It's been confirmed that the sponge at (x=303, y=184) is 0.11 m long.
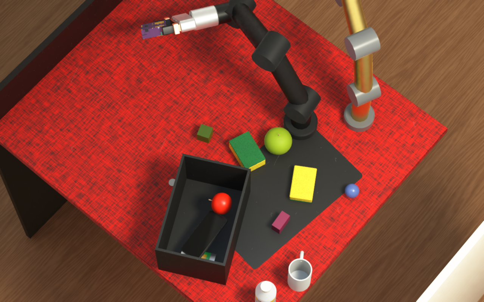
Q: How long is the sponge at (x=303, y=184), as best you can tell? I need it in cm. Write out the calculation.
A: True span = 11.0 cm (given)
There's nothing to calculate: the length is 11.0 cm.
